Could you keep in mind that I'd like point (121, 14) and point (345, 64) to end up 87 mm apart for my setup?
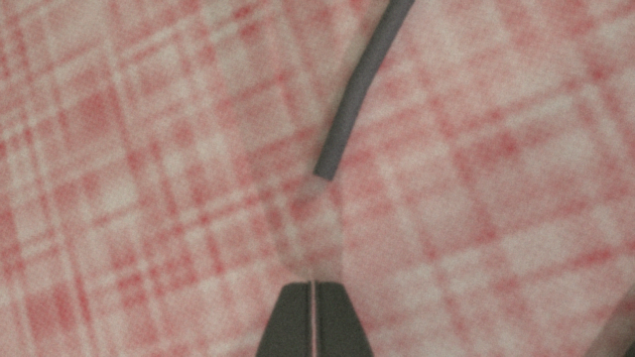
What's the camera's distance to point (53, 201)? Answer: 125 mm
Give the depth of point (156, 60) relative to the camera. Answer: 120 mm
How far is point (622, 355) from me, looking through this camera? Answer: 84 mm
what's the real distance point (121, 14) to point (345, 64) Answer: 73 mm
